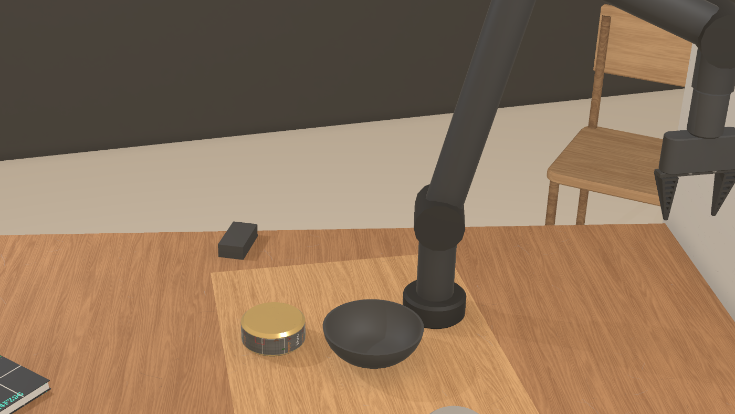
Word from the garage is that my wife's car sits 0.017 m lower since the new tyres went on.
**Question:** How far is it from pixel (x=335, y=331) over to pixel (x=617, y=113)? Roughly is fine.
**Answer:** 3.5 m

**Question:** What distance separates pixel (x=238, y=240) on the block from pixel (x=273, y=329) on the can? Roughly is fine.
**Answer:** 0.3 m

